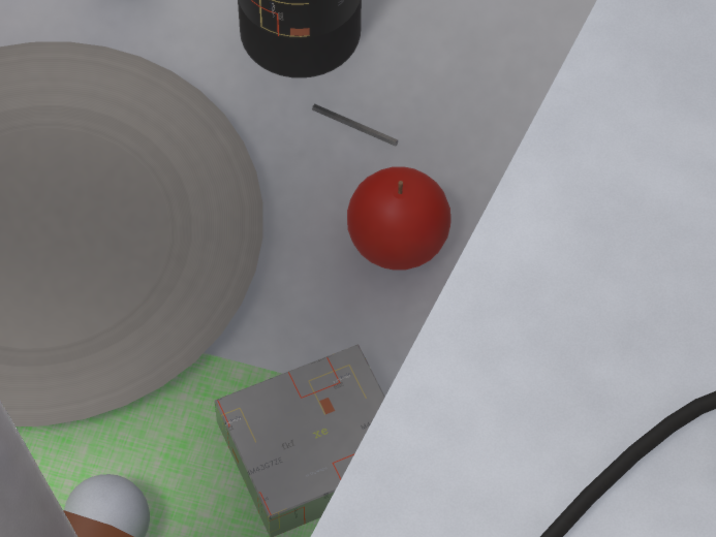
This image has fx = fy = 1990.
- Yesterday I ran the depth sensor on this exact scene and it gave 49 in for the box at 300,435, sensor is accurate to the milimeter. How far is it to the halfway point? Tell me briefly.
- Going by the figure you gave, it's 24.5 in.
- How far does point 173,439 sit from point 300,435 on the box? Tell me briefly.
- Straight line: 3.5 in.
